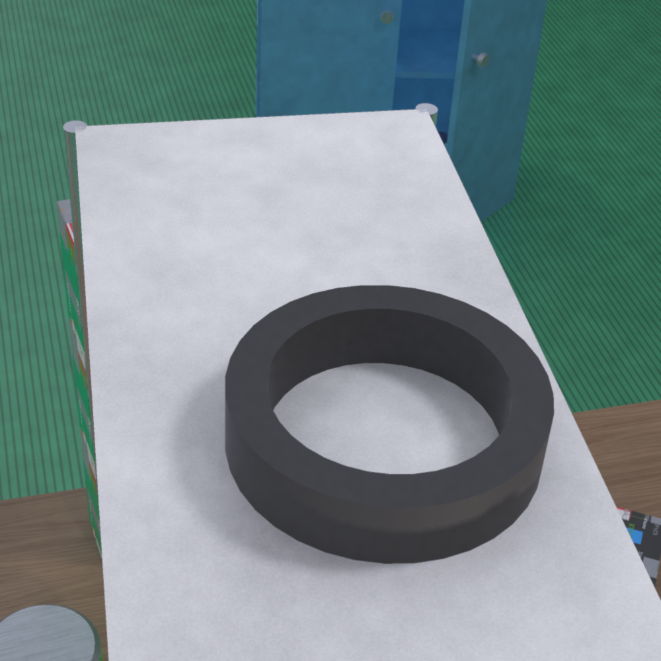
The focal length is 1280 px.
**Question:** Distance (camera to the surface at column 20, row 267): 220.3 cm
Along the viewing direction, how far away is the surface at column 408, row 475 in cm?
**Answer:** 32.2

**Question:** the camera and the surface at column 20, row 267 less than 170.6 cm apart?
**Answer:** No

